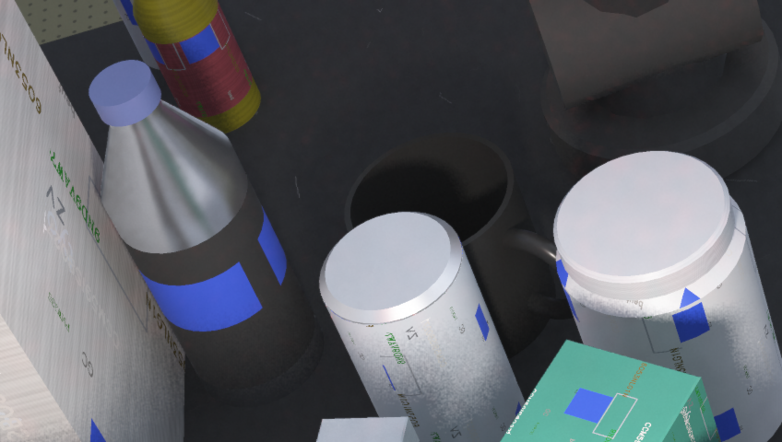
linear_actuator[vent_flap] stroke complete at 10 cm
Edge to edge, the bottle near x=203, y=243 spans 6.5 cm.
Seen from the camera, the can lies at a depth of 96.2 cm.
